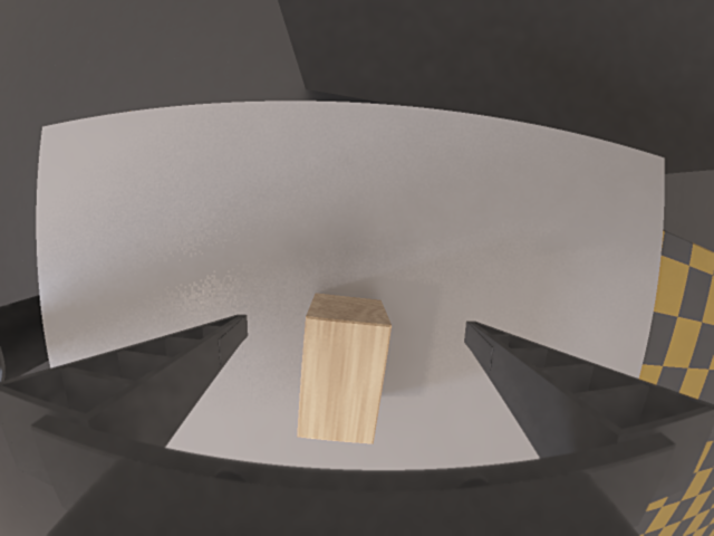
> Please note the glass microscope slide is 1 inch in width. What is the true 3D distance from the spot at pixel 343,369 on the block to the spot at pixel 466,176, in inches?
6.7 inches
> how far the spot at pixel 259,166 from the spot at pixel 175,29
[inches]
51.6 inches
